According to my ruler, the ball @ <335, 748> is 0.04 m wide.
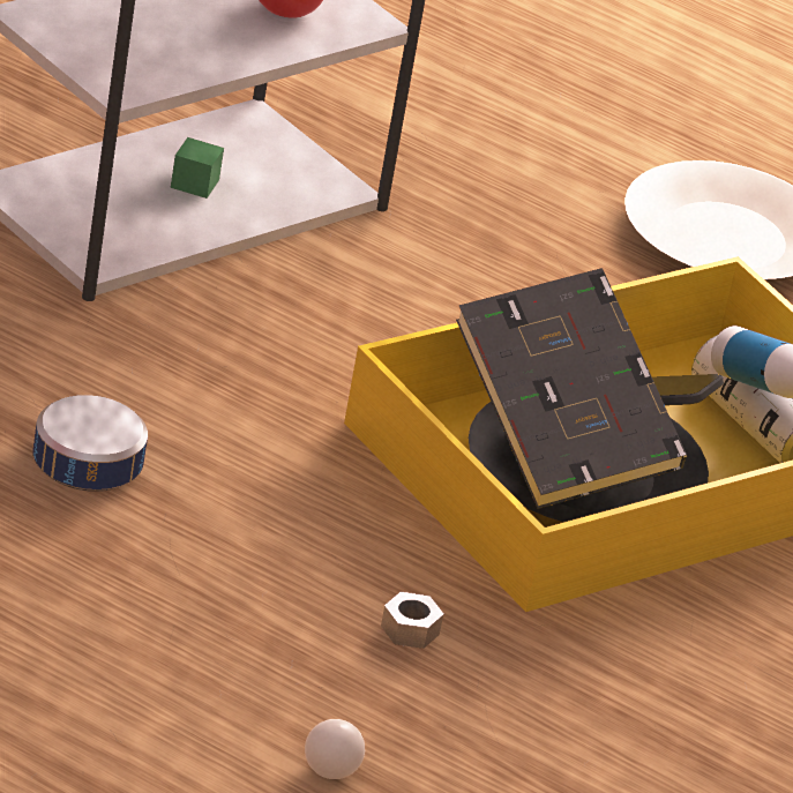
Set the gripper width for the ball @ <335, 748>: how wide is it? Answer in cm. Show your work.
Actual size ≈ 4.0 cm (given)
No estimate is needed, so the answer is 4.0 cm.
